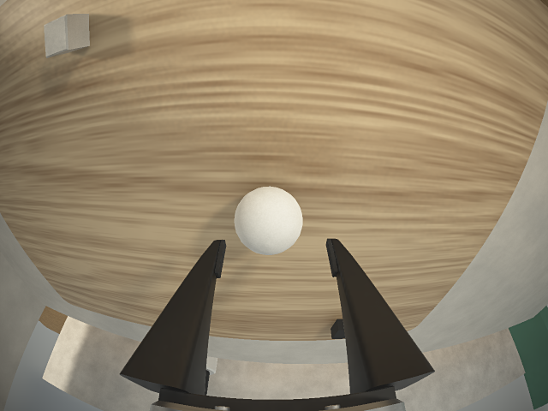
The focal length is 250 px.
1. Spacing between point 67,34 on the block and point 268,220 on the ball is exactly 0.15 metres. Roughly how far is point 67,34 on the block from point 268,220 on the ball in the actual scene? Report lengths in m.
0.15 metres.
